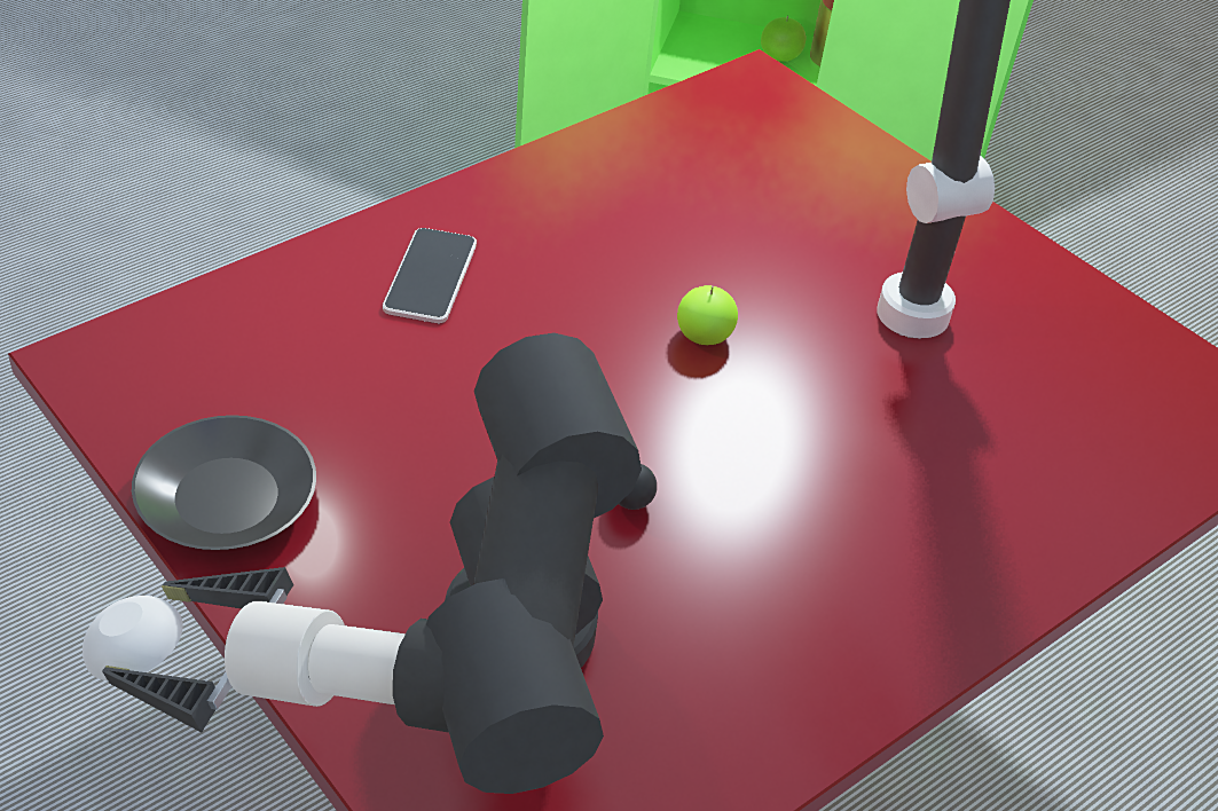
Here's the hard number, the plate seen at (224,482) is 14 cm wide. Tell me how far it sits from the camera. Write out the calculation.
Real size ≈ 14.0 cm (given)
Opposite edges: (132, 482), (315, 482)
Size in the image = 315 - 132 = 183 px
Focal length ≈ 1550 px
Depth = focal length * real size / size in the image = 1550 * 14.0 / 183 = 118.6 cm
